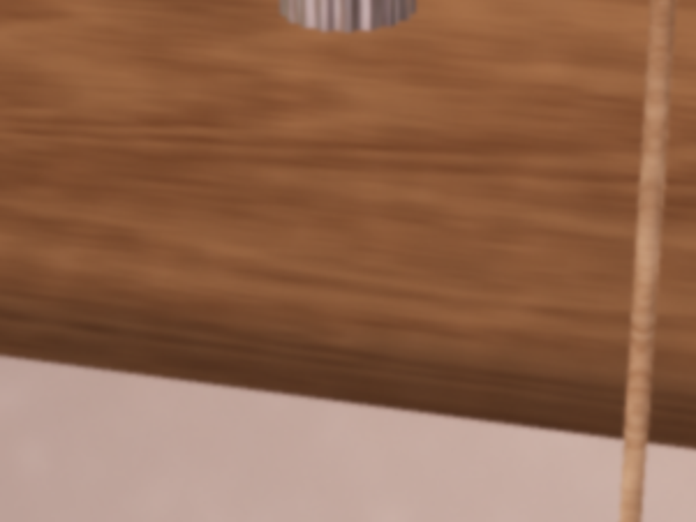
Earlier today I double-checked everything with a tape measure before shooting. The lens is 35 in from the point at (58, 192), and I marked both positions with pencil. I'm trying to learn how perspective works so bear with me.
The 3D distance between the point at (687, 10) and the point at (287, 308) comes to 9.4 in.
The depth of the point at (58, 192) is 35 in.
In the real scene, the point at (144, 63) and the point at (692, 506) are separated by 13.6 in, point to point.
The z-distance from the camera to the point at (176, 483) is 25.5 in.
